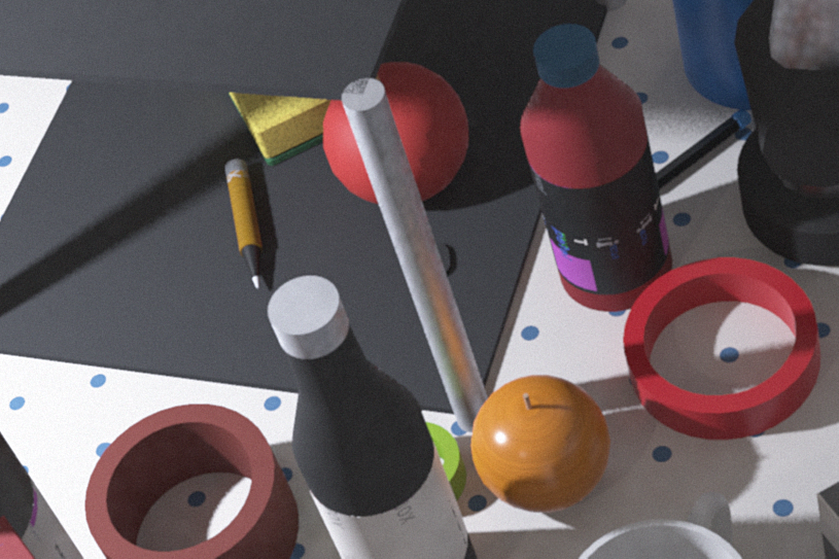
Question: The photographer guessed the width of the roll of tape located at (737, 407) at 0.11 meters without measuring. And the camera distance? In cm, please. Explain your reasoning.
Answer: Actual size ≈ 9.5 cm
Opposite edges: (626, 360), (818, 336)
Size in pixels = √((818 - 626)² + (360 - 336)²) = 193 px
Focal length ≈ 2060 px
Depth = focal length × actual size / size in pixels = 2060 × 9.5 / 193 = 101.4 cm
